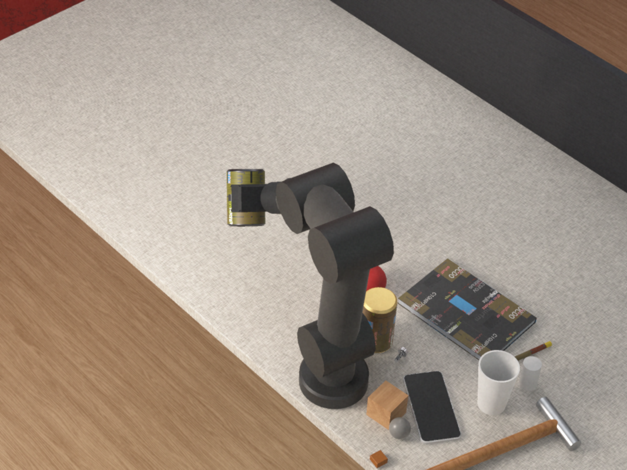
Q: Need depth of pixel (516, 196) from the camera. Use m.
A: Pixel (516, 196) sits about 2.91 meters away.
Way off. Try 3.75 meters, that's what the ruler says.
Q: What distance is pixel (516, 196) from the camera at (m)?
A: Depth: 3.75 meters.
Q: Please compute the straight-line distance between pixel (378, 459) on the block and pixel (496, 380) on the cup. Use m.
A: Straight line: 0.32 meters.
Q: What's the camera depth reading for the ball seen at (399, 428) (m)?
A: It's 3.13 meters away.
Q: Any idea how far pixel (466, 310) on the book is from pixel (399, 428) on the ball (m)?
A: I get 0.43 meters.
